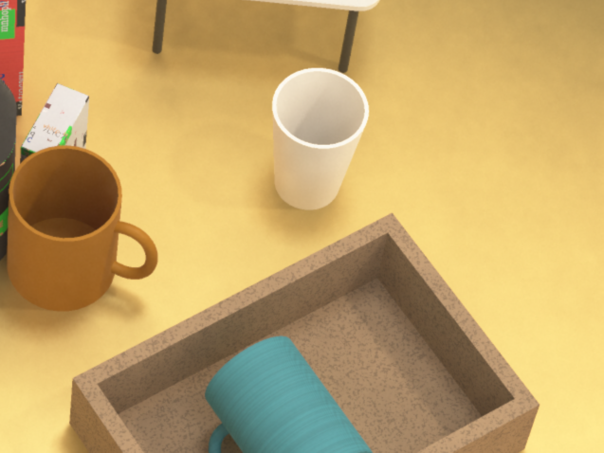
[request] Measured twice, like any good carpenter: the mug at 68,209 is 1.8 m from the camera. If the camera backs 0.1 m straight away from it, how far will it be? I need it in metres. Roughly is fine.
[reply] That would be 1.9 m.
